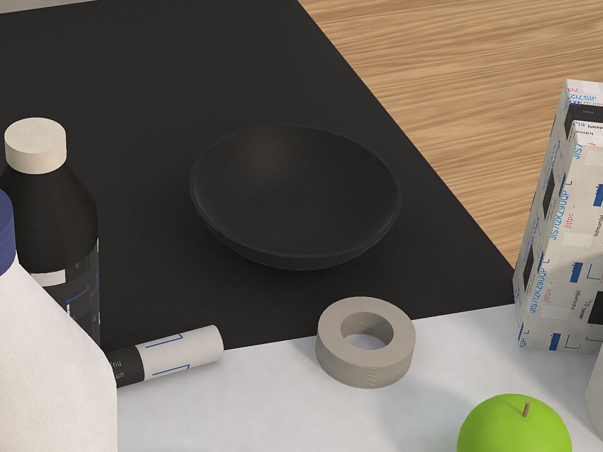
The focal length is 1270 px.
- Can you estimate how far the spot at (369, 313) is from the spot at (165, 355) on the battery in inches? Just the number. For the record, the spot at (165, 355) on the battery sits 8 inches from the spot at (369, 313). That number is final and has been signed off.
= 8
